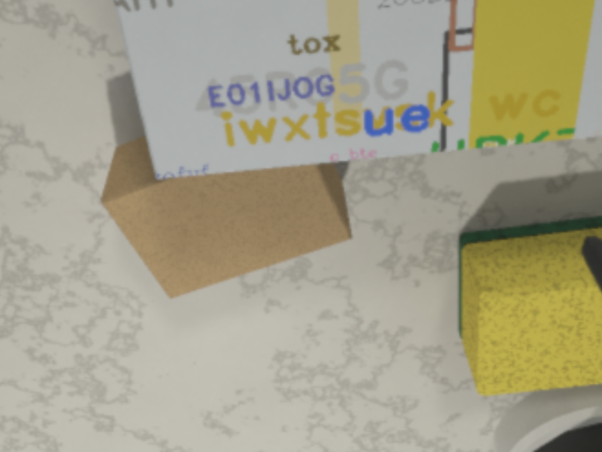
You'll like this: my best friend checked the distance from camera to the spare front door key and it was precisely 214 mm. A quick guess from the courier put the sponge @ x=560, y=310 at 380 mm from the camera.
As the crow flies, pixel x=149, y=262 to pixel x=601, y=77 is 157 mm.
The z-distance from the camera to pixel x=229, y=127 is 172 mm.
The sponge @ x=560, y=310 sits 276 mm from the camera.
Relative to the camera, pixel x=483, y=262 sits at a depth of 282 mm.
